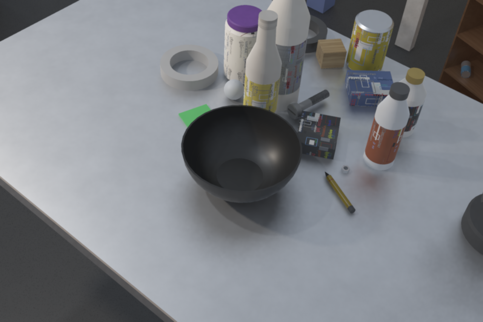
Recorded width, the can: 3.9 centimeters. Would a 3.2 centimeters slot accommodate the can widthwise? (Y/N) N.
